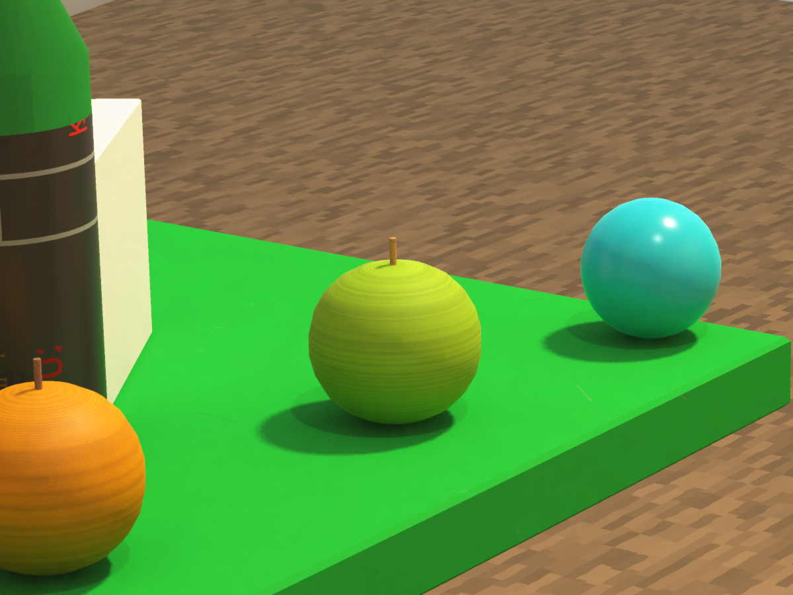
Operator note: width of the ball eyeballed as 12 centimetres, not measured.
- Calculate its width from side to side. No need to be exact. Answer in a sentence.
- The ball measures 6 centimetres across.
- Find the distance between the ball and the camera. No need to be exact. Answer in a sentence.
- The ball is at a depth of 120 centimetres.
